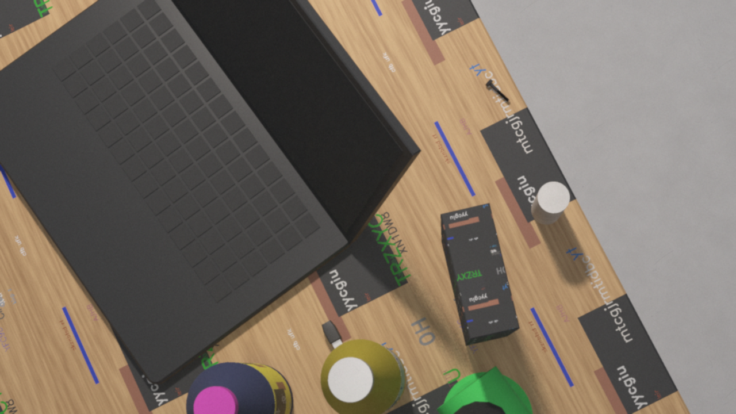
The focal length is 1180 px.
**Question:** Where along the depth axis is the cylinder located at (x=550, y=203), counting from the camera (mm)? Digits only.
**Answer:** 958

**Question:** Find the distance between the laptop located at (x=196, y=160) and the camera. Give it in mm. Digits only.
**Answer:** 1046

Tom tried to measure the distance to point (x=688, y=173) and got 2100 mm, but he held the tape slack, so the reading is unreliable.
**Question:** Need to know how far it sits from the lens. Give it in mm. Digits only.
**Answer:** 1943

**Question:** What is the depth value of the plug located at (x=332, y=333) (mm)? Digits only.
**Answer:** 1015

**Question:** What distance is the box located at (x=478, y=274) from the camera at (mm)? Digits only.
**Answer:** 847

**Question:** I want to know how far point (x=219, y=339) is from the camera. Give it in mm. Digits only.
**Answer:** 1024

